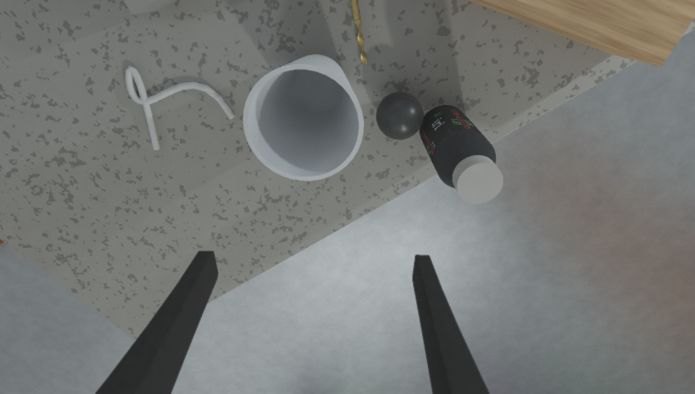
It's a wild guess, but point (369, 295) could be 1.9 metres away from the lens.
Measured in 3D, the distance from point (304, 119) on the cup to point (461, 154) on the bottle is 0.134 metres.
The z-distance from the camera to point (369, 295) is 1.624 metres.
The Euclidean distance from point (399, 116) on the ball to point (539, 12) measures 0.115 metres.
